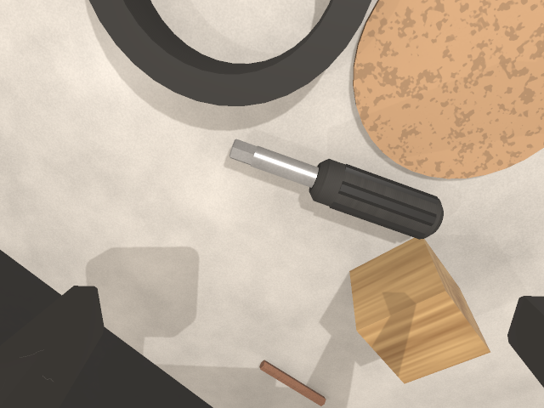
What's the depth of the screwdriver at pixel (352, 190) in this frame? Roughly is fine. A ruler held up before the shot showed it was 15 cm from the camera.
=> 15 cm
